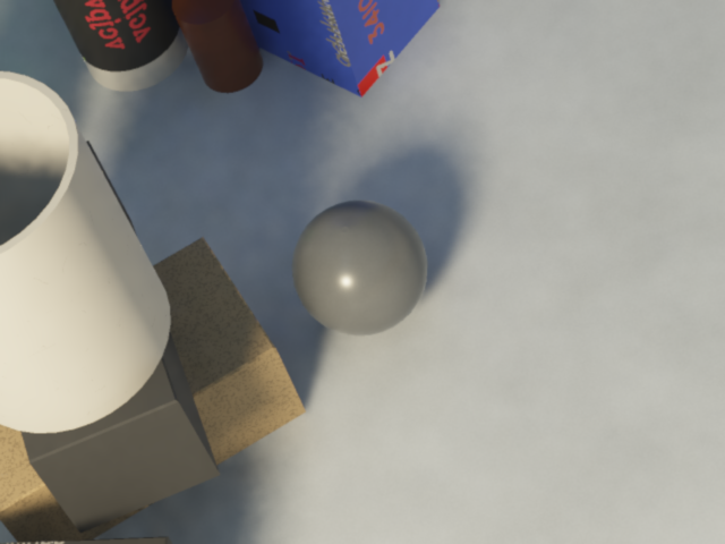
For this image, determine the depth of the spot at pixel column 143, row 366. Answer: 732mm
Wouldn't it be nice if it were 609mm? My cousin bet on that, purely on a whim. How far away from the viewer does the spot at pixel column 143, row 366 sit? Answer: 732mm
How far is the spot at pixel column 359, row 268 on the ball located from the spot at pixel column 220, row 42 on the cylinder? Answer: 160mm
